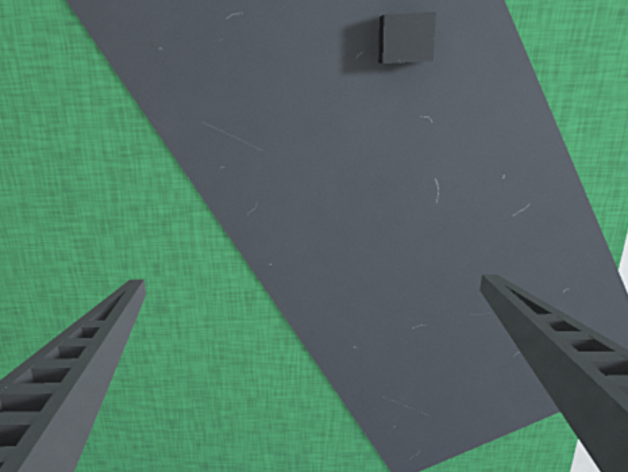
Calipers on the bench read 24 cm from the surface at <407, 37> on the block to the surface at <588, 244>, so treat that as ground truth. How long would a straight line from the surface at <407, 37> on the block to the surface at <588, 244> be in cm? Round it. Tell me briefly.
24 cm, going by the figure you gave.
